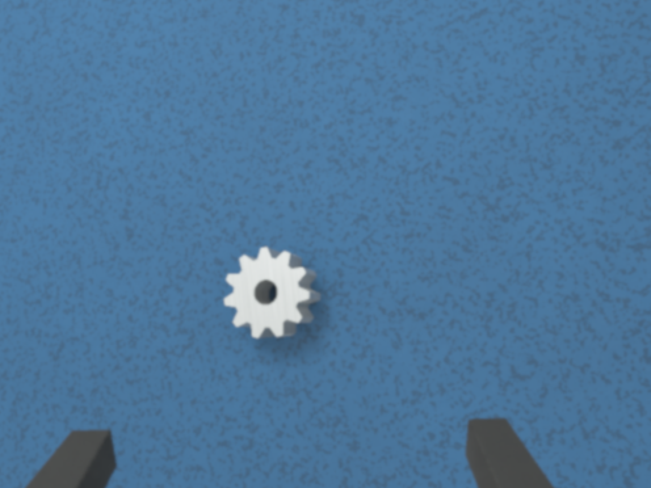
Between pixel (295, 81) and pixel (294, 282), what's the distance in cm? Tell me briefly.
Between pixel (295, 81) and pixel (294, 282), the distance is 9.8cm.
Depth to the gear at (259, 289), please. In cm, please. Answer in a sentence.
Seen from the camera, the gear at (259, 289) lies at a depth of 21.7cm.
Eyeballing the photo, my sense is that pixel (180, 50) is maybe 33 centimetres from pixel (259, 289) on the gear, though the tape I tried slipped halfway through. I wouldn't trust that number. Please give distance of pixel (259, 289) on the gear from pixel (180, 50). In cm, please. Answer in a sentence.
In the real scene, pixel (259, 289) on the gear and pixel (180, 50) are separated by 13.3cm, point to point.
